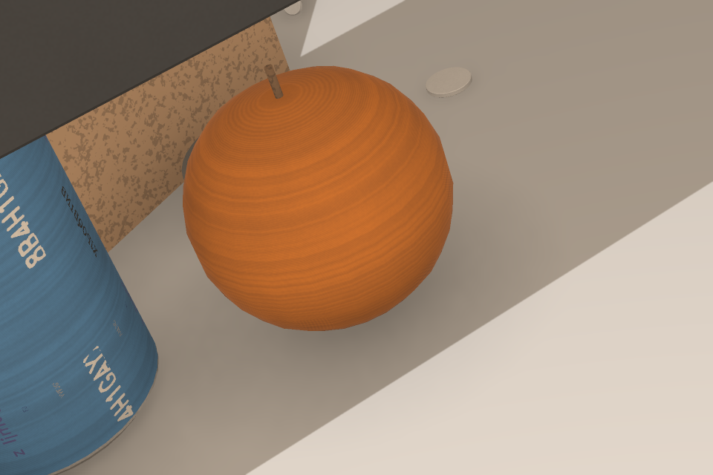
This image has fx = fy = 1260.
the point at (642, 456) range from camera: 0.325m
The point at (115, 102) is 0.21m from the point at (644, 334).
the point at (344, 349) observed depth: 0.386m
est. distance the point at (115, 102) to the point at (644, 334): 0.21m
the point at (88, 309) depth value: 0.362m
